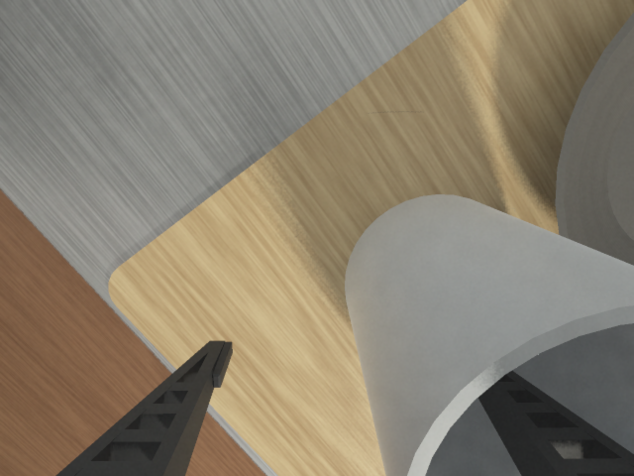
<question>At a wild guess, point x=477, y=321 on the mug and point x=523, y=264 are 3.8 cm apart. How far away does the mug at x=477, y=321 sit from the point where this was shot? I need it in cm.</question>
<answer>6.9</answer>
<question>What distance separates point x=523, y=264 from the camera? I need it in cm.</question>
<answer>7.9</answer>
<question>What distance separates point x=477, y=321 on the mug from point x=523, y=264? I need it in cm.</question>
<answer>1.9</answer>
